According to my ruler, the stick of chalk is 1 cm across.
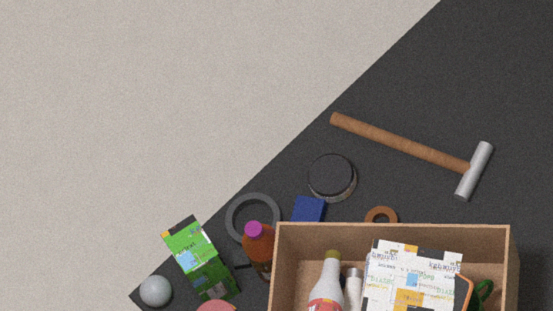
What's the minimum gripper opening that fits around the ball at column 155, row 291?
It's about 6 cm across.
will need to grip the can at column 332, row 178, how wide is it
That'd be about 8 cm.
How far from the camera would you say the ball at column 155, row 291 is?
Roughly 402 cm.
